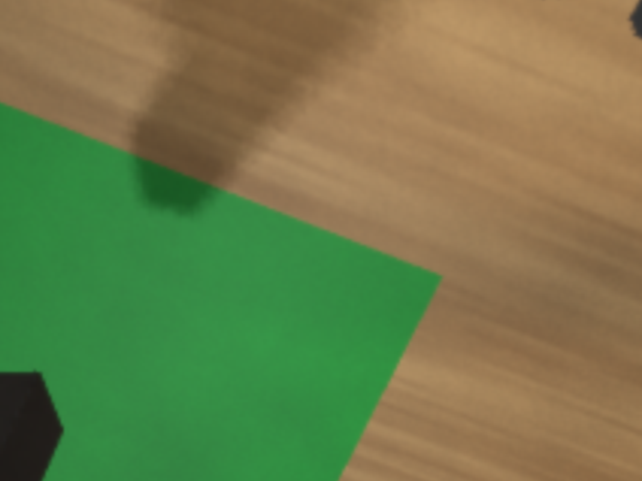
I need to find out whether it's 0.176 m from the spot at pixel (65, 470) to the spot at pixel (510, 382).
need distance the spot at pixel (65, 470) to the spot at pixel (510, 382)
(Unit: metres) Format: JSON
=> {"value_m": 0.087}
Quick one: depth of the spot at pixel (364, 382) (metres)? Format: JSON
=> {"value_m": 0.124}
